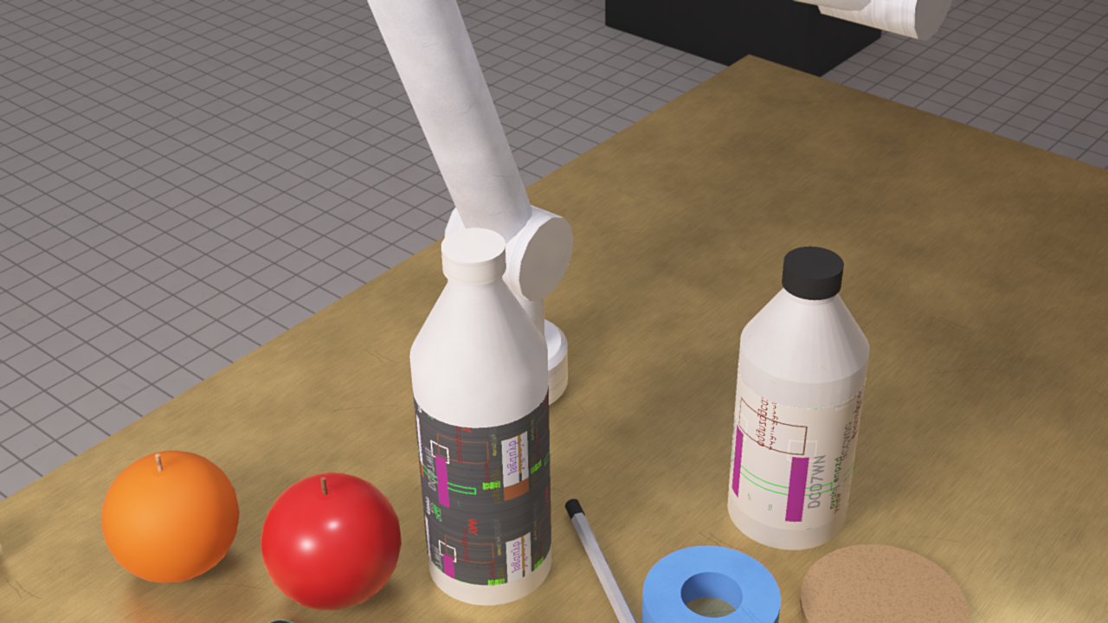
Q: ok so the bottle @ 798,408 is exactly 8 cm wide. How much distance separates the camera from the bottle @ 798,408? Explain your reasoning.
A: Actual size ≈ 8.0 cm, as given
Edges: (737, 389), (861, 406)
Size in pixels = √((861 - 737)² + (406 - 389)²) = 125 px
Focal length ≈ 1430 px
Depth = focal length · actual size / size in pixels = 1430 · 8.0 / 125 = 91.5 cm
